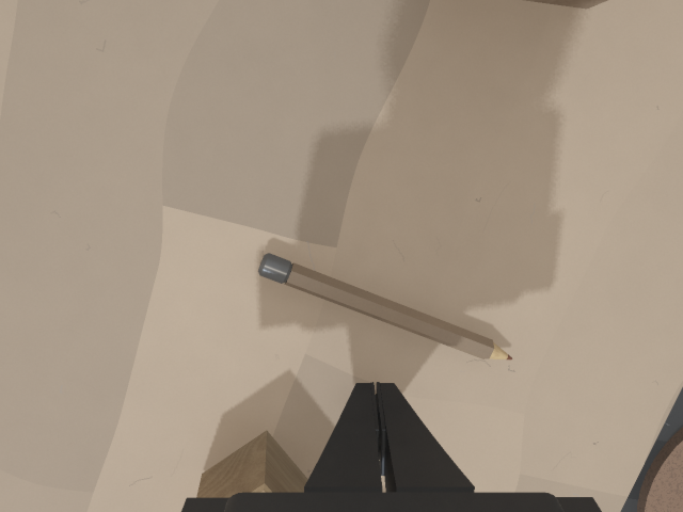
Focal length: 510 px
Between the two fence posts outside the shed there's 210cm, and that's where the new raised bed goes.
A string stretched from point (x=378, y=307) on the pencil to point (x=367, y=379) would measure 2.9cm.
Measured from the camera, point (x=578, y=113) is 15.9cm away.
